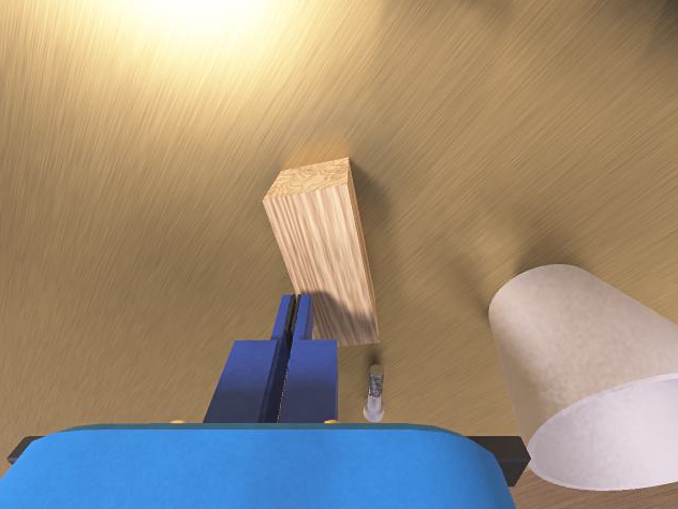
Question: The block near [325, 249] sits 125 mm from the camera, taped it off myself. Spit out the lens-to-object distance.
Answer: It's 125 mm, as stated.

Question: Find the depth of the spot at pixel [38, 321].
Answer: It's 207 mm away.

